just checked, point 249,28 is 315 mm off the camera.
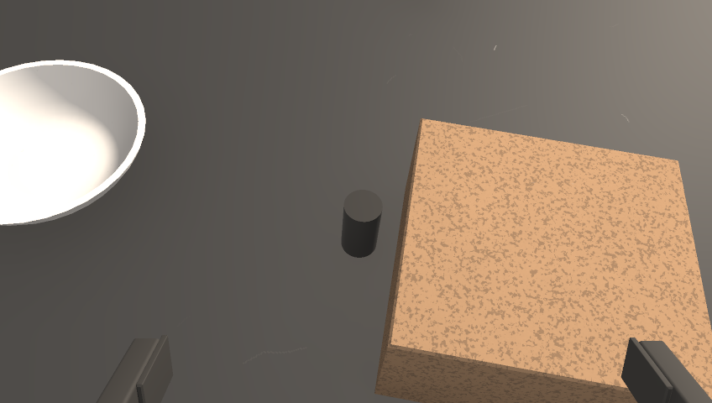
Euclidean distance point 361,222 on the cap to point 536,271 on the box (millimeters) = 65
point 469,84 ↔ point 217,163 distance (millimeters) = 135
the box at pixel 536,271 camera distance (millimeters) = 184
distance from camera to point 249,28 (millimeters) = 315
